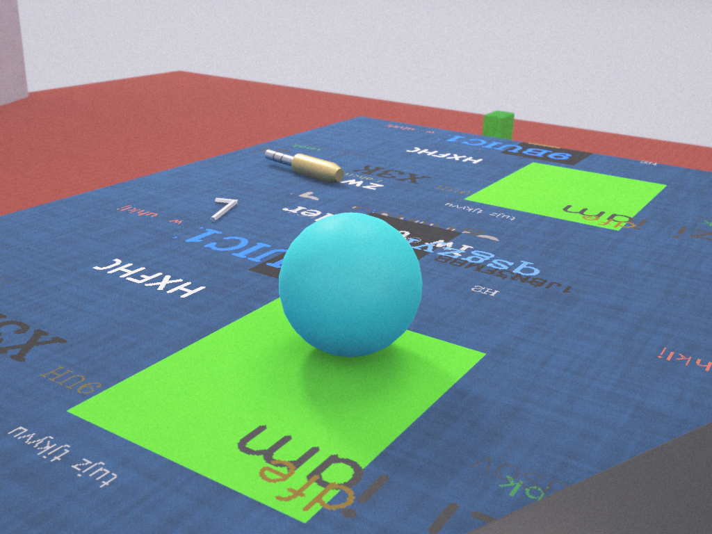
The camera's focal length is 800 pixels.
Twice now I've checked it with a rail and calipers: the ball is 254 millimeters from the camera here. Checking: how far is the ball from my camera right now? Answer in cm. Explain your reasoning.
Depth ≈ 25.4 cm (given)
Answer: 25.4 cm
